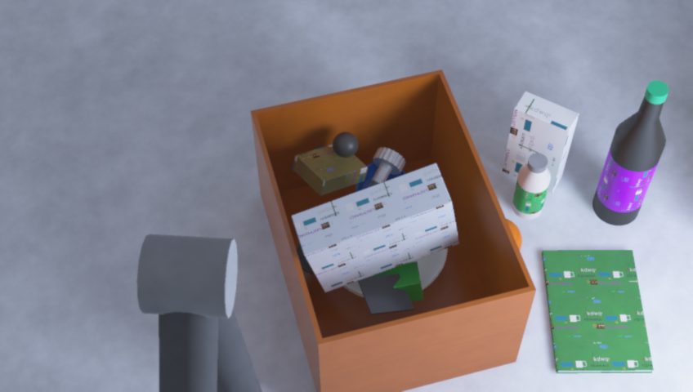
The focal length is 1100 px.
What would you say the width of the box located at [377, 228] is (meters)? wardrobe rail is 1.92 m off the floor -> 0.21 m.
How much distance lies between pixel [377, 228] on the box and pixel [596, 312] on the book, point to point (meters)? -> 0.42 m.
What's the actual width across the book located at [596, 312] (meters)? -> 0.14 m.
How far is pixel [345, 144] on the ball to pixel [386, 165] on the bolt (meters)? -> 0.07 m.
